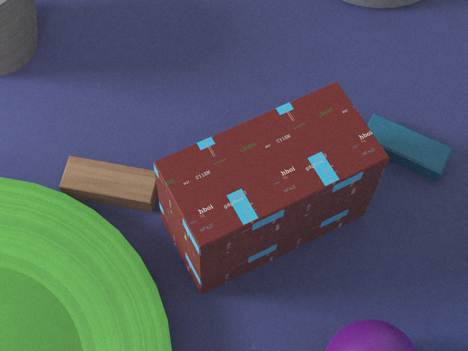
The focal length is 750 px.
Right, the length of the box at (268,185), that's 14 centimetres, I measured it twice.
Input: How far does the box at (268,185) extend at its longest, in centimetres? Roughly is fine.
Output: It's 14 centimetres long.
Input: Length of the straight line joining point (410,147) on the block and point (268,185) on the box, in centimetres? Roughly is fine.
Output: 14 centimetres
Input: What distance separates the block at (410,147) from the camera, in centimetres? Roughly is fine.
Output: The depth is 51 centimetres.
